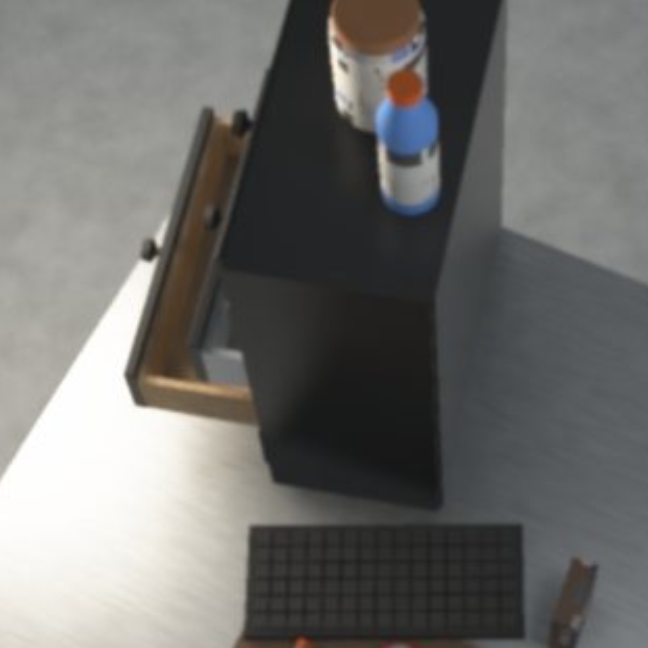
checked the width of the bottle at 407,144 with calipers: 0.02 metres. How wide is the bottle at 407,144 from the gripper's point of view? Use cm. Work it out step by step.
Physical size = 2.0 cm (from the question)
So the width is 2.0 cm.
